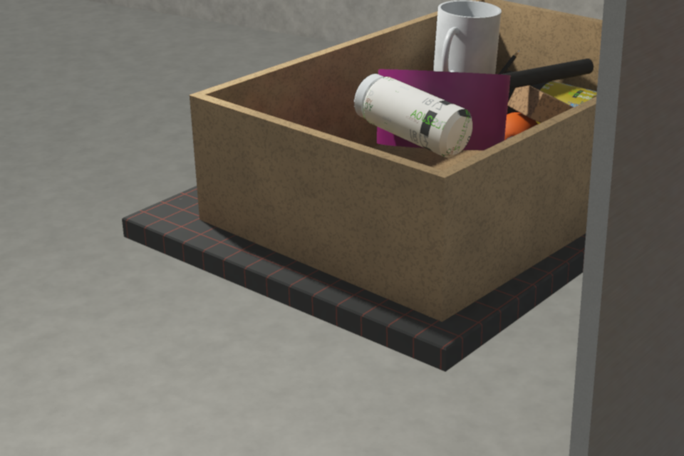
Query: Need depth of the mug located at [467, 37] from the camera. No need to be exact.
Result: 164 cm
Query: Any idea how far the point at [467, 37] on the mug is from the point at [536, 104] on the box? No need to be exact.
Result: 15 cm
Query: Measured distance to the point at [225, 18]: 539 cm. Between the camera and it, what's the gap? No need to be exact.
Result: 539 cm
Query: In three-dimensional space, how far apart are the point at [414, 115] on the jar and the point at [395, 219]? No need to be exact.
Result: 17 cm
